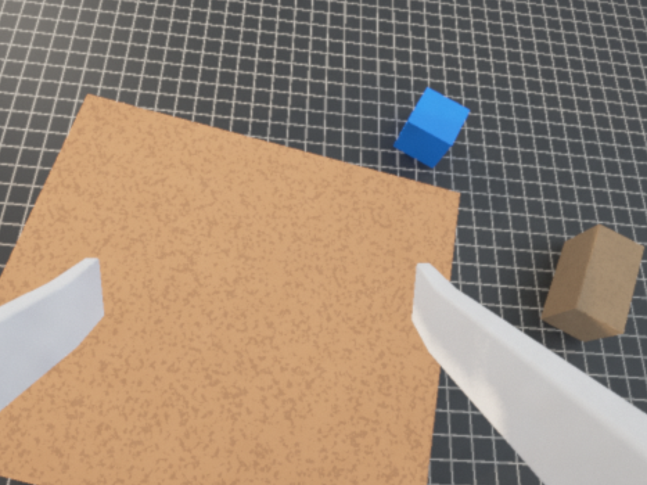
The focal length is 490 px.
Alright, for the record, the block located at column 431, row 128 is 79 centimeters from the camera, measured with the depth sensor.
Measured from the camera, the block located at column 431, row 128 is 79 centimeters away.
